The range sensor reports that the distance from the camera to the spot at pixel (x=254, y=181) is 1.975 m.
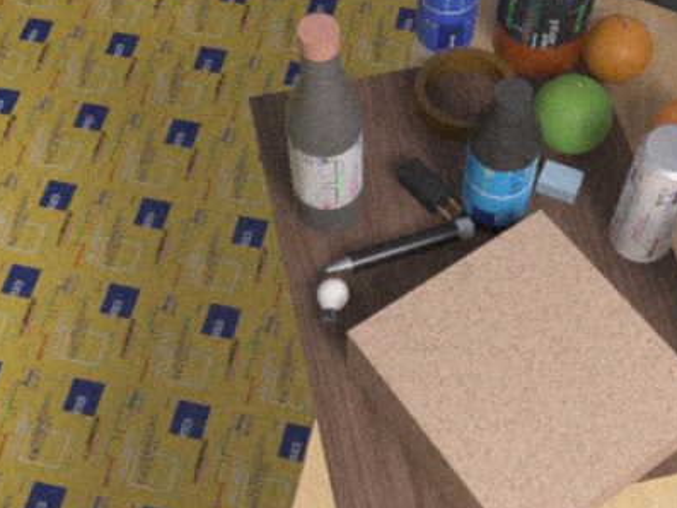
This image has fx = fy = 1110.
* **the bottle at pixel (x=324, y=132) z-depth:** 0.844 m
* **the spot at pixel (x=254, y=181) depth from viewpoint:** 1.975 m
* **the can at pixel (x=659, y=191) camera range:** 0.849 m
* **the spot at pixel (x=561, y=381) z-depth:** 0.819 m
